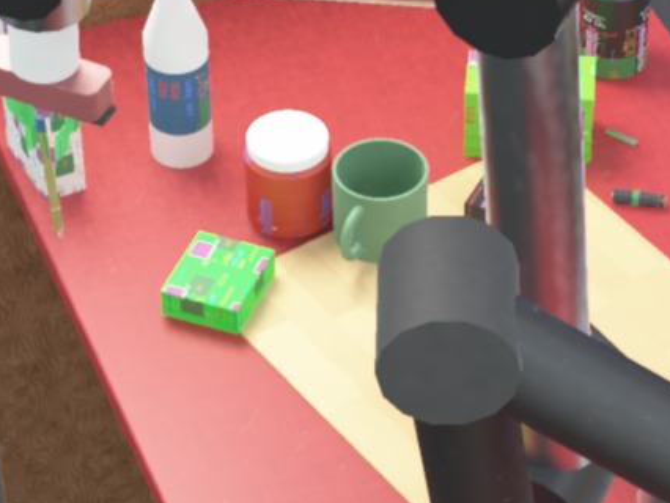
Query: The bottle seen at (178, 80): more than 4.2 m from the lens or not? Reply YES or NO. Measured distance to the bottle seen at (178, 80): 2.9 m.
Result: NO.
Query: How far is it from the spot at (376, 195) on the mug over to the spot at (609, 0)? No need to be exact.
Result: Between the spot at (376, 195) on the mug and the spot at (609, 0), the distance is 0.3 m.
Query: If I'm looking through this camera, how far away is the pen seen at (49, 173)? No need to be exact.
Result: The camera sees the pen seen at (49, 173) at a depth of 2.5 m.
